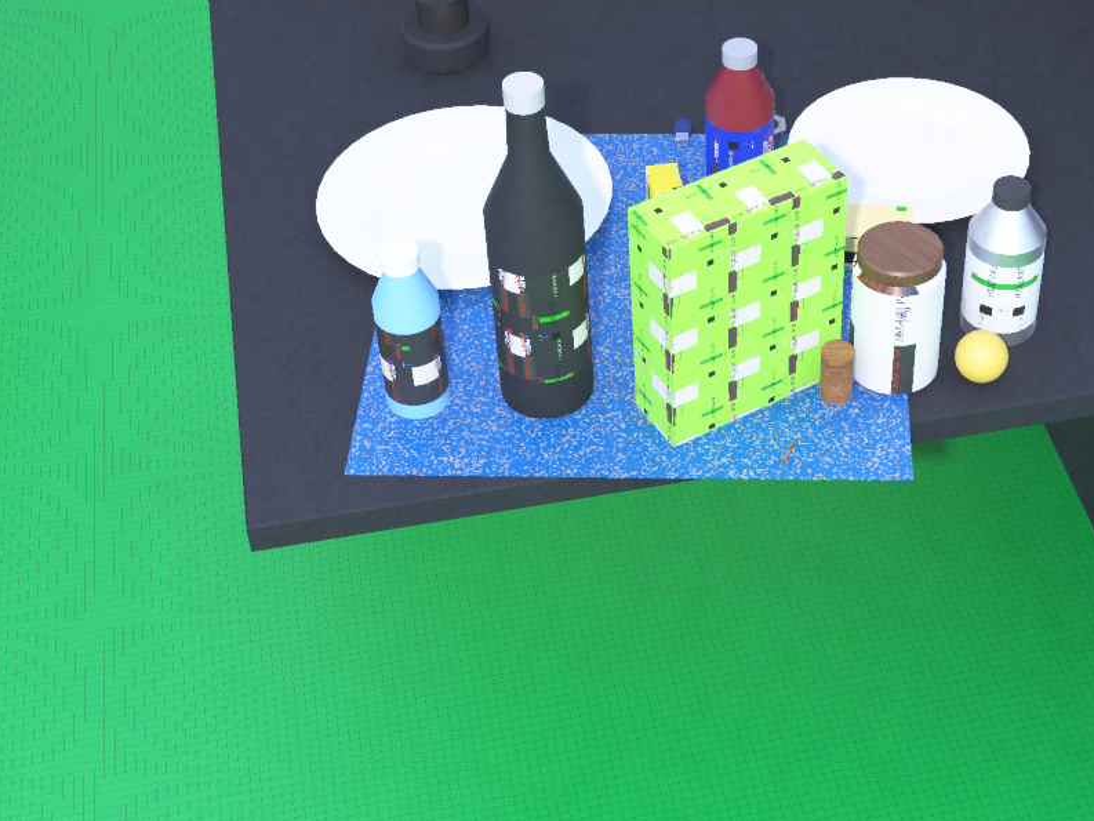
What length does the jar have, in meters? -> 0.14 m.
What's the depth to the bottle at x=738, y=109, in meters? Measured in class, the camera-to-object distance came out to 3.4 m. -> 3.4 m.
